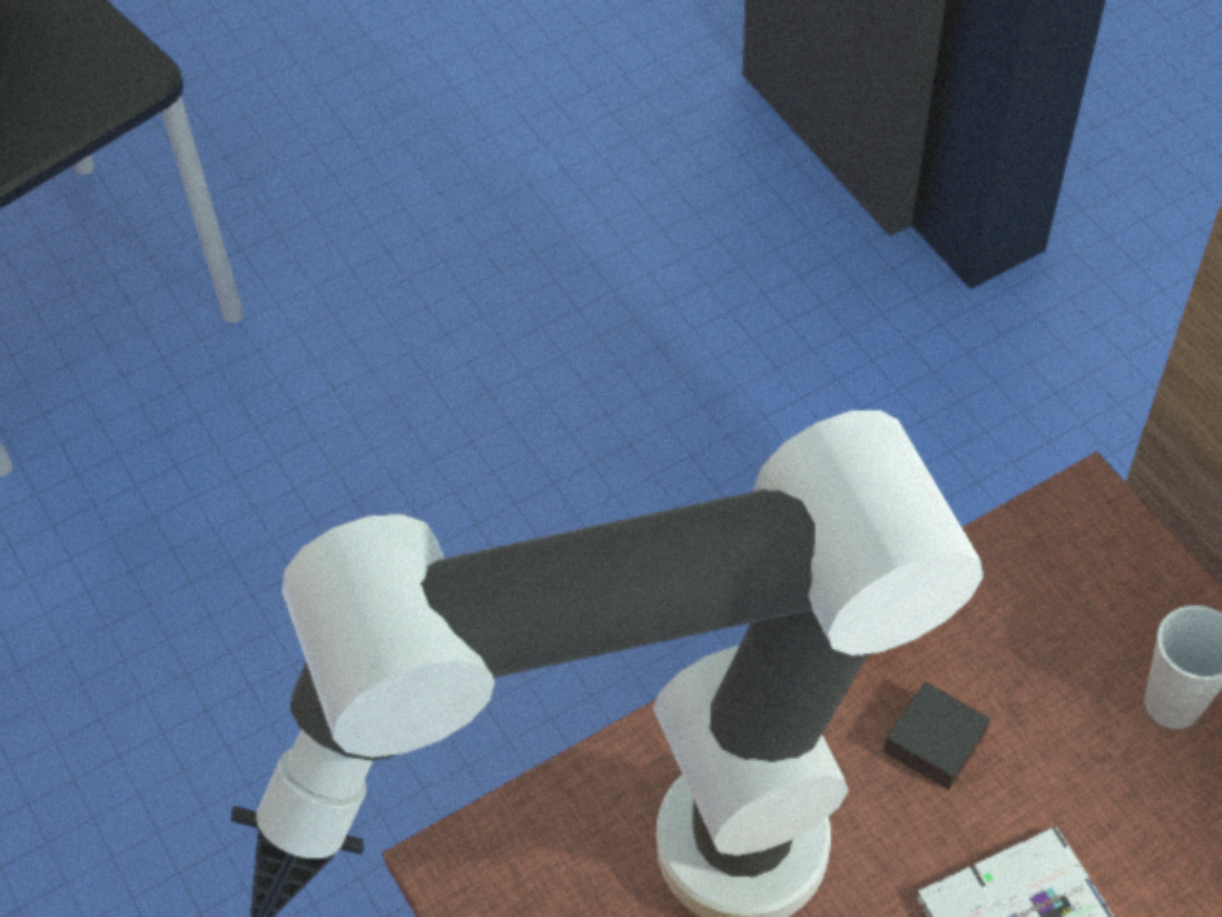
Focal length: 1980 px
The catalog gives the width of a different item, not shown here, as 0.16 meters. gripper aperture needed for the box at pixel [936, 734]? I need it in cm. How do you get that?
Depth ~ 162.9 cm
Edges: (902, 714), (971, 756)
Size in pixels = sqrt((971 - 902)**2 + (756 - 714)**2) = 81 px
Physical size = depth * size in pixels / focal length = 162.9 * 81 / 1980 = 6.7 cm
